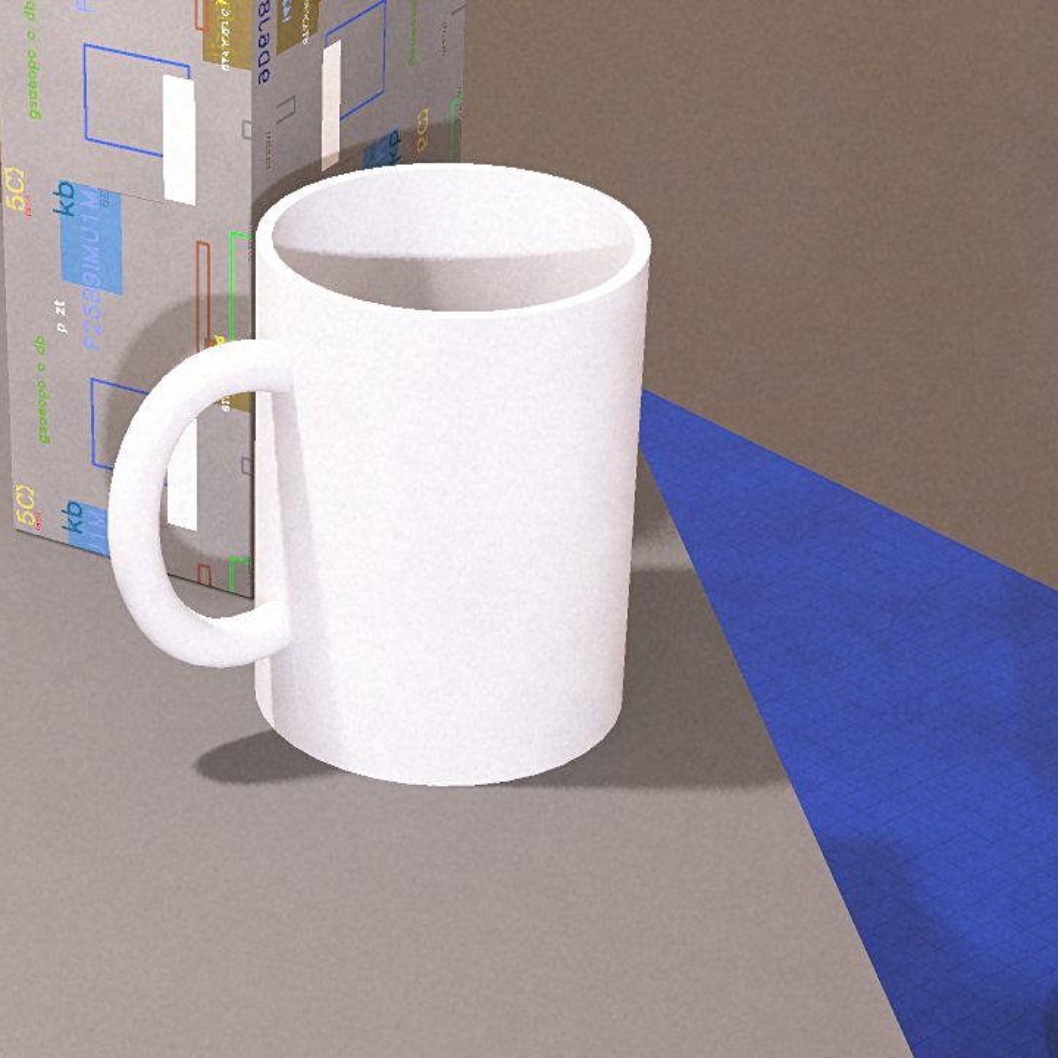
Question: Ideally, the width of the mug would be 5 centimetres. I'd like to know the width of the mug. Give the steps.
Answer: Distance from the camera: about 65.7 cm
Endpoints: (119, 454), (633, 486)
Span in the image = sqrt((633 - 119)^2 + (486 - 454)^2) = 515 px
Focal length: about 3390 px
Actual span = distance from the camera * span in the image / focal length = 65.7 * 515 / 3390 = 10.0 cm
